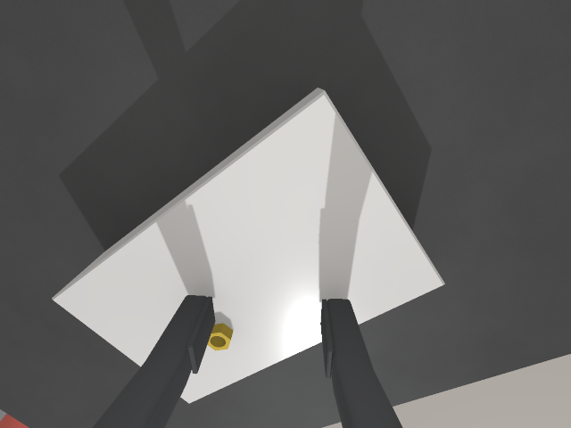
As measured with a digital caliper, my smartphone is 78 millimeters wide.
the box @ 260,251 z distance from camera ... 103 millimeters
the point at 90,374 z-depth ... 194 millimeters
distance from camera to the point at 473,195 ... 128 millimeters
